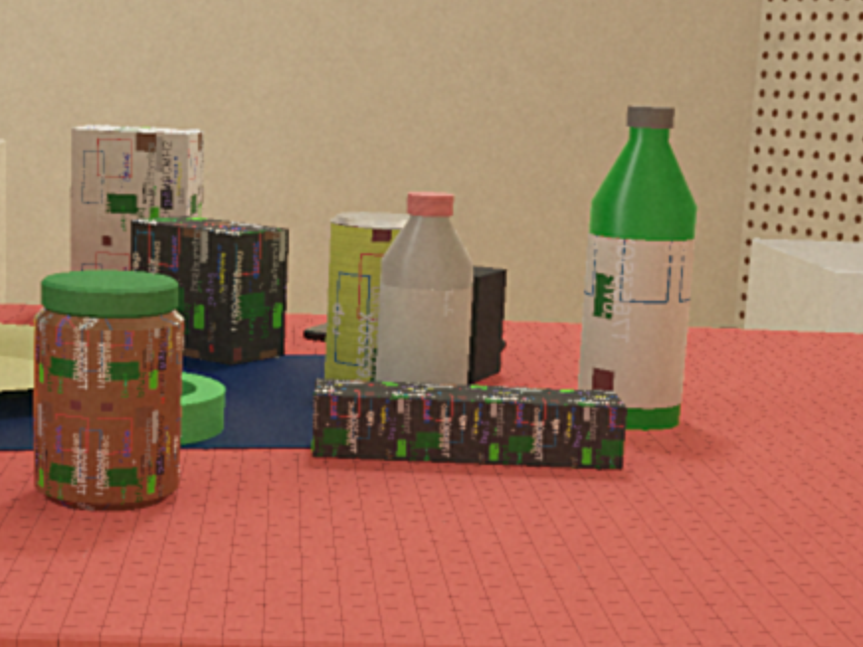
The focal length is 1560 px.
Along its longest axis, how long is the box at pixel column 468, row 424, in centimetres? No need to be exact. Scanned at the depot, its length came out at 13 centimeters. 13 centimeters
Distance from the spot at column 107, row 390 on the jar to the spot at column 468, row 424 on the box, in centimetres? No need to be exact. approximately 17 centimeters
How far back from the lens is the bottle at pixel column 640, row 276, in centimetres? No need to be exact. approximately 72 centimeters
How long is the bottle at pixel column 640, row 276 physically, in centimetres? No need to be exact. approximately 15 centimeters
